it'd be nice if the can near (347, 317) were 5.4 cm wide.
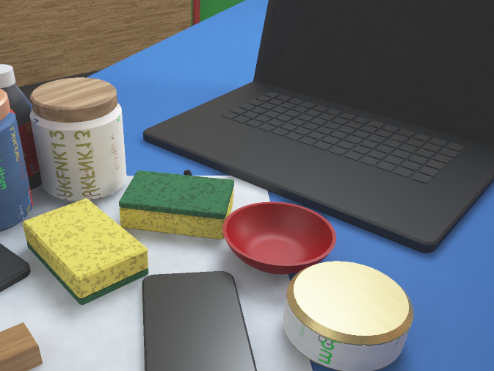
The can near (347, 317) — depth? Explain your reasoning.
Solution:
Actual span ≈ 8.0 cm
Edge pixels: (286, 296), (406, 336)
Span in the image = √((406 − 286)² + (336 − 296)²) = 126 px
Focal length ≈ 530 px
Distance from the camera = focal length × actual span ÷ span in the image = 530 × 8.0 ÷ 126 = 33.7 cm
